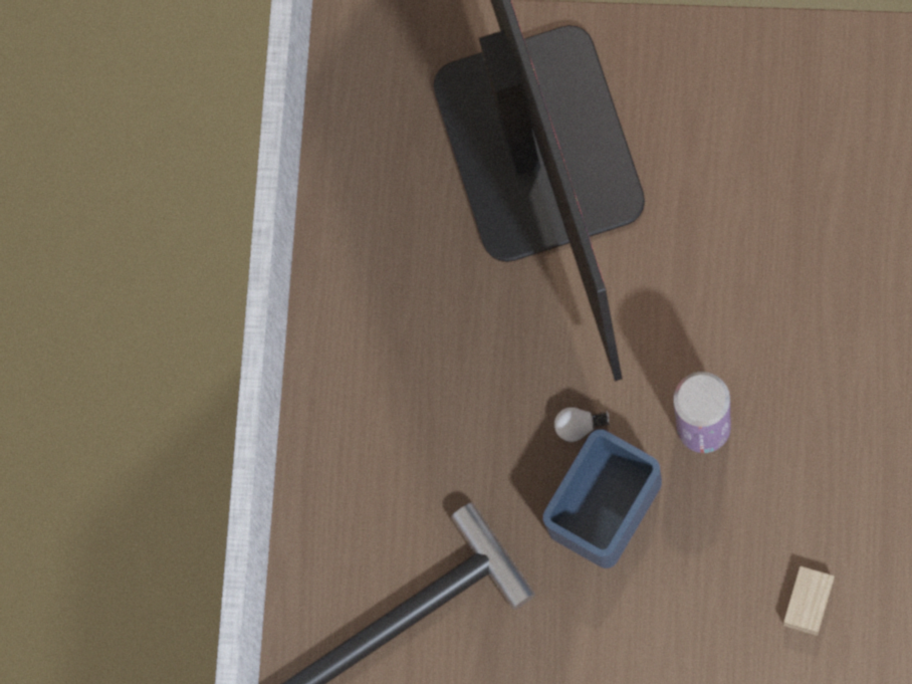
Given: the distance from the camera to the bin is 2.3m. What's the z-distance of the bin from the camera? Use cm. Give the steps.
Distance from the camera = 230.0 cm (as stated)
No estimate is needed, so the answer is 230.0 cm.
